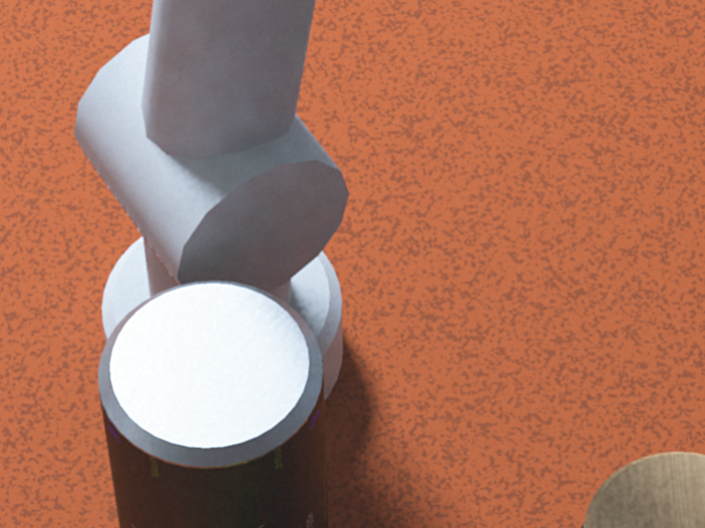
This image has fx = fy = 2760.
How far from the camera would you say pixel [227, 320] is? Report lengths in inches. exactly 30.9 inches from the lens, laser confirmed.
30.9 inches
